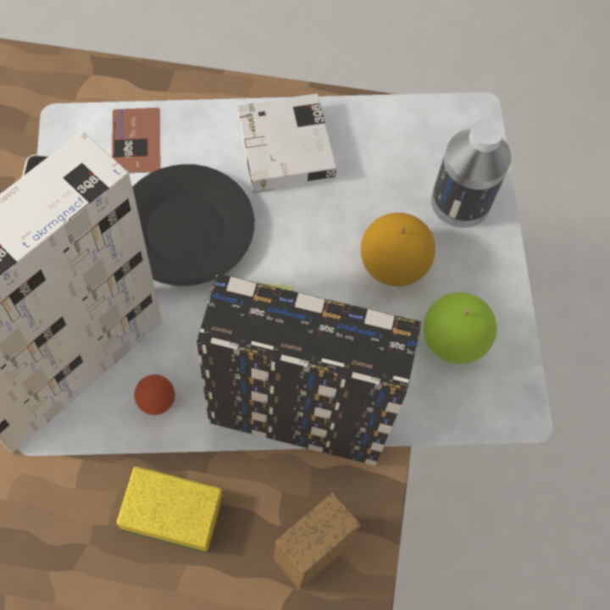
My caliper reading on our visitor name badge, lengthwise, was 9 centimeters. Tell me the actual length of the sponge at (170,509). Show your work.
Depth ≈ 87.5 cm
Endpoints: (125, 497), (216, 521)
Apparent span = √((216 - 125)² + (521 - 497)²) = 94 px
Focal length ≈ 960 px
Real span = depth · apparent span / focal length = 87.5 · 94 / 960 = 8.6 cm
